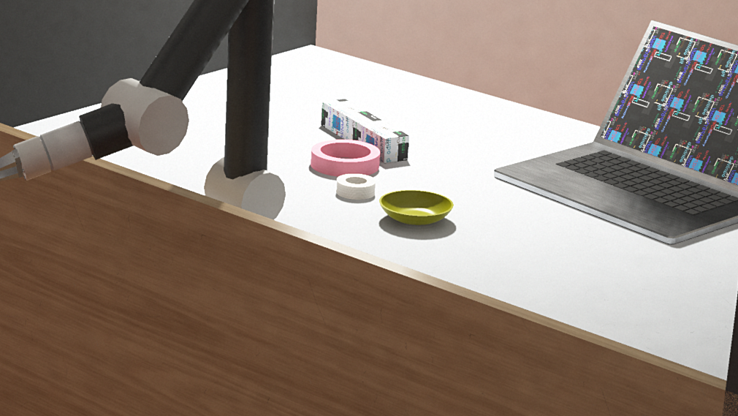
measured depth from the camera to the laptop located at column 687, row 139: 3.17 m.
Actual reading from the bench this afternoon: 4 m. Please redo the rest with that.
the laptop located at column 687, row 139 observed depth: 4 m.
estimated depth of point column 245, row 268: 2.96 m.
